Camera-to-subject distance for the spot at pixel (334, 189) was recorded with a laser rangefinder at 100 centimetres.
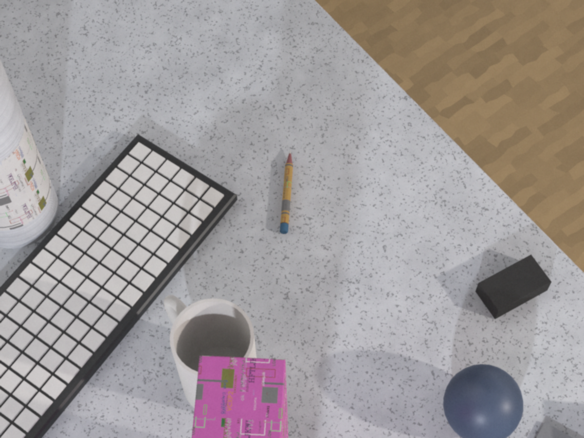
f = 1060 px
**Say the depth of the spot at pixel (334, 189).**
100 centimetres

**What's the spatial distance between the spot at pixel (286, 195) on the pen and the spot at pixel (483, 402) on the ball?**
27.3 centimetres

